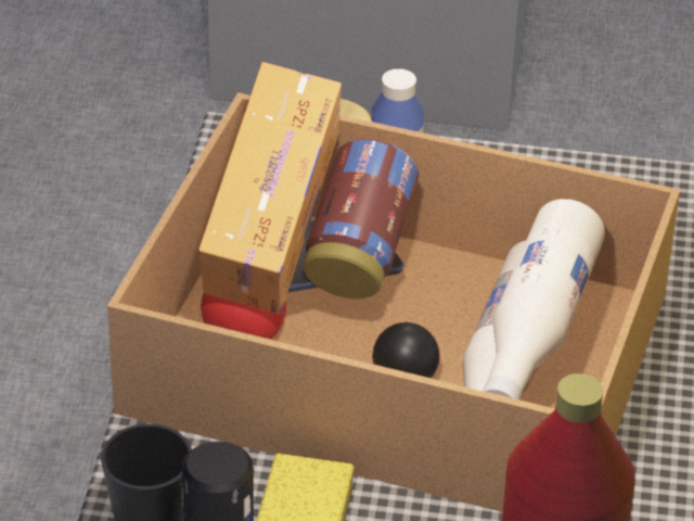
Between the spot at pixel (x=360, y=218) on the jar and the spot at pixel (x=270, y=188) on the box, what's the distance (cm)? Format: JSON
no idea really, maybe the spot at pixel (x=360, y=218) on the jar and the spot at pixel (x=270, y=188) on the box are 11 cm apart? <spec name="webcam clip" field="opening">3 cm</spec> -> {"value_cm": 9}
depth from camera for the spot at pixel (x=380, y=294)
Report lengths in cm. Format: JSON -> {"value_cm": 214}
